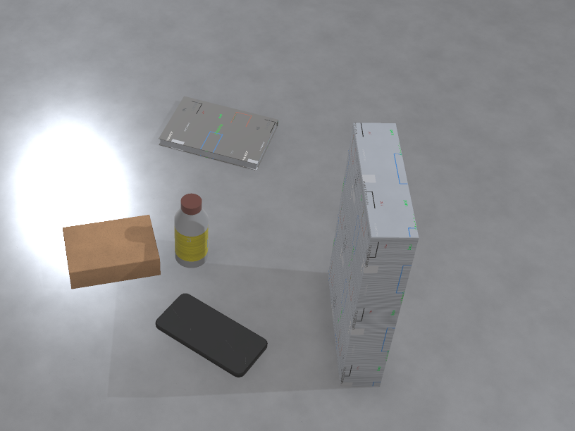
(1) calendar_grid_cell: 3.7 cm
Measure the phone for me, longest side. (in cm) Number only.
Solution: 14.8
